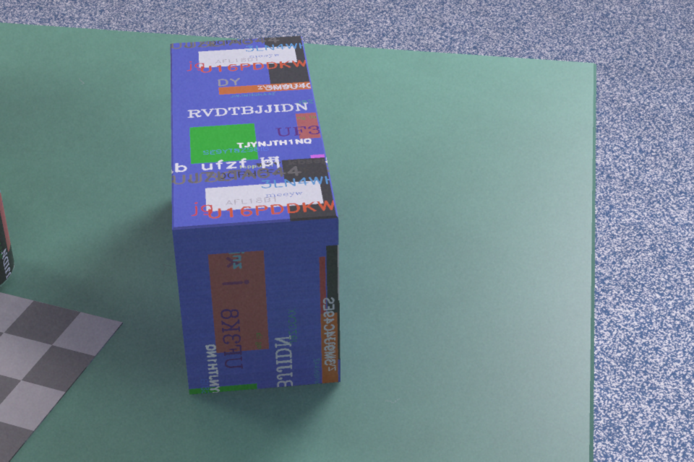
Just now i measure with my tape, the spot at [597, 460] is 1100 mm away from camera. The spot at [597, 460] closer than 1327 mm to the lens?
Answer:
Yep.
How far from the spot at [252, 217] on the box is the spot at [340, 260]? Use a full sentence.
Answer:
Measured in 3D, the distance from the spot at [252, 217] on the box to the spot at [340, 260] is 104 mm.
